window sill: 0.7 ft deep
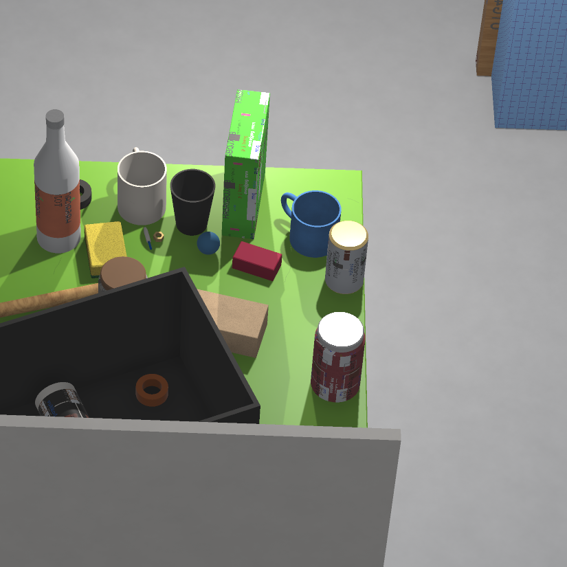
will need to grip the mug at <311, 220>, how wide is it 0.3 ft
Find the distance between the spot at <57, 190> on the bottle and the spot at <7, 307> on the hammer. 0.7 ft
